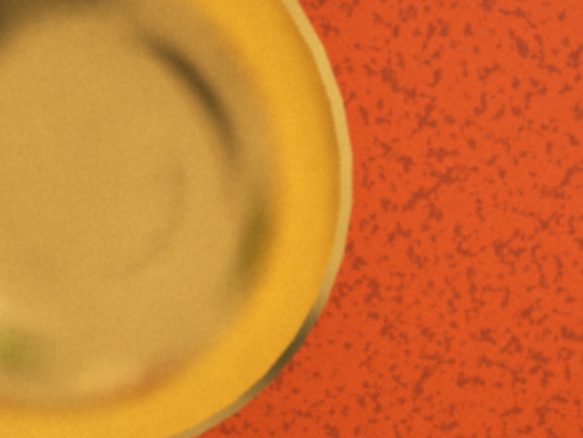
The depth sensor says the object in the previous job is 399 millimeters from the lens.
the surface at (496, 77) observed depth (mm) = 185
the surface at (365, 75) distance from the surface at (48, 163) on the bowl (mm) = 105
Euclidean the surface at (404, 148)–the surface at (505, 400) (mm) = 98
